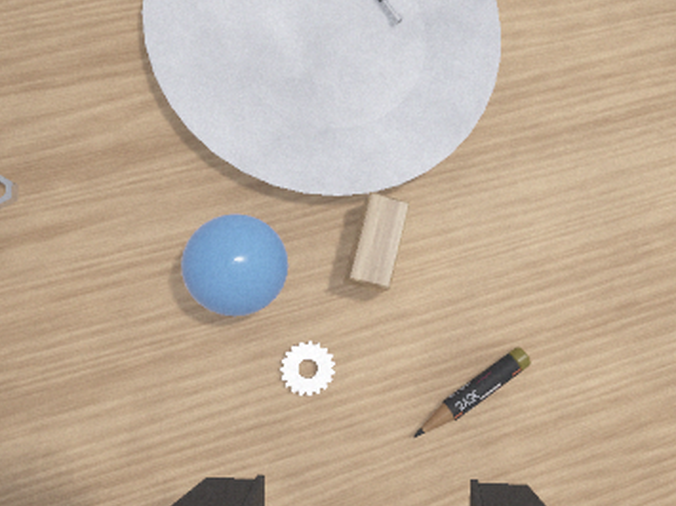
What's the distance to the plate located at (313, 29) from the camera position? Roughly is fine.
40 centimeters.

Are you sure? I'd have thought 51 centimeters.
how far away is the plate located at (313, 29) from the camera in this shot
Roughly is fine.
40 centimeters.

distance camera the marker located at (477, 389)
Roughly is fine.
37 centimeters.

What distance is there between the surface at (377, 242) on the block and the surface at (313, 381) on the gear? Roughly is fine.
9 centimeters.

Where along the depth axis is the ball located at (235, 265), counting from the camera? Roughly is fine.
33 centimeters.

